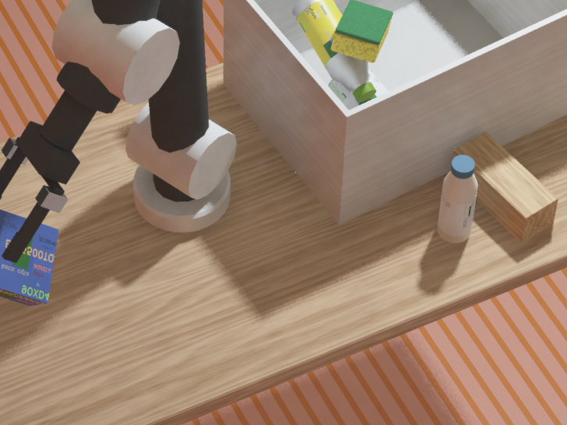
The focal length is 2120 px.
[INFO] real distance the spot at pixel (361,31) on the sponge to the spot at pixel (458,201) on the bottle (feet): 0.9
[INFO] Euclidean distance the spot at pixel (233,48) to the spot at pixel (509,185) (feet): 1.4
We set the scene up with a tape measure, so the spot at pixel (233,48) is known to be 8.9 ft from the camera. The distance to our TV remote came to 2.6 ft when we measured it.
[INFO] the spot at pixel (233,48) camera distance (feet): 8.9
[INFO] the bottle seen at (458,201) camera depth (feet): 8.4
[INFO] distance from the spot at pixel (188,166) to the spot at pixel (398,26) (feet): 1.5
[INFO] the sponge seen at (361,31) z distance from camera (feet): 8.6
